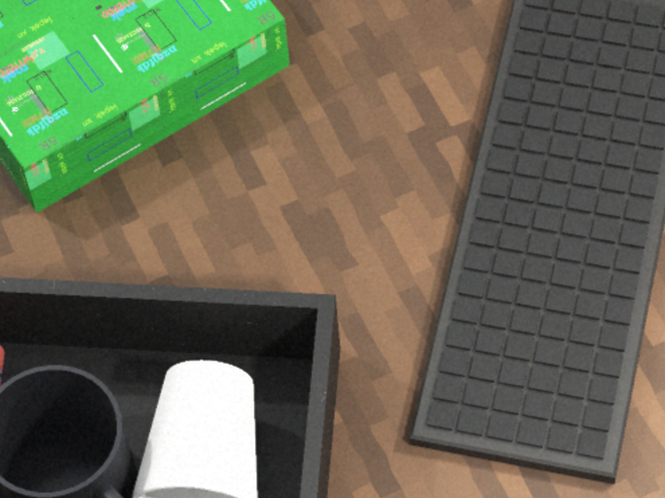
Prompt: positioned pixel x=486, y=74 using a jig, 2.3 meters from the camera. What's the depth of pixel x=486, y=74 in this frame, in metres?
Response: 2.3 meters

